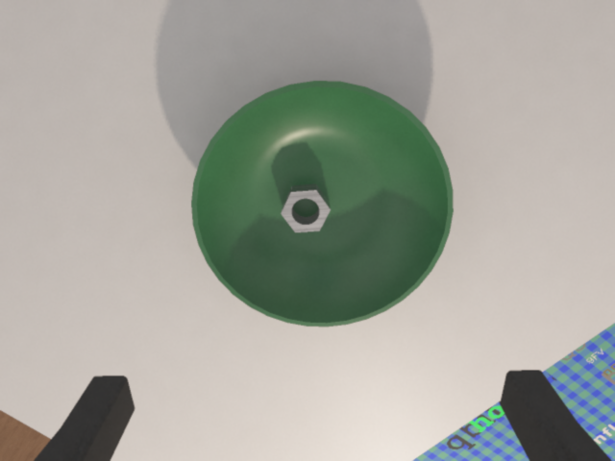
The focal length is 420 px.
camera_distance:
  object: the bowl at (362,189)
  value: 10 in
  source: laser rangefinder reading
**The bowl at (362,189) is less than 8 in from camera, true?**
no

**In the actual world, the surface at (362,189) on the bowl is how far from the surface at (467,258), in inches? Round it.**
Straight line: 3 in.

